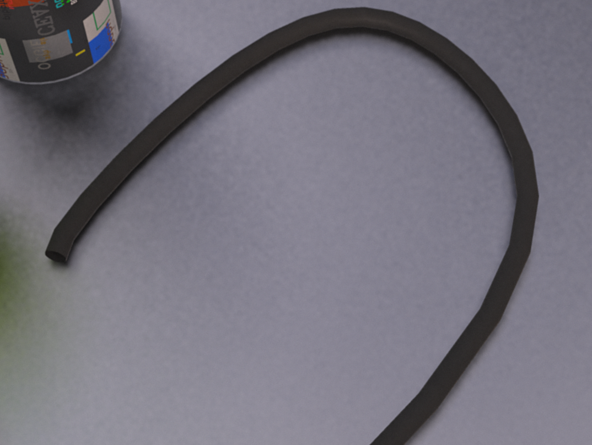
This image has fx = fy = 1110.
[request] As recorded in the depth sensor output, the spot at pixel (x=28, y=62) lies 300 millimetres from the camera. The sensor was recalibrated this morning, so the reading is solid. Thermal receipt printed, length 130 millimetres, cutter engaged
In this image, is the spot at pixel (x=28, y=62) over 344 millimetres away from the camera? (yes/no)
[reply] No
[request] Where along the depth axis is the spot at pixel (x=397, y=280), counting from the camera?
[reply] That's 280 millimetres.
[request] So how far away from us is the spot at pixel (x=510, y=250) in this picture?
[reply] The camera is 279 millimetres from the spot at pixel (x=510, y=250).
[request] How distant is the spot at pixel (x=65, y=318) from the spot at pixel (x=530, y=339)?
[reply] Straight line: 115 millimetres.
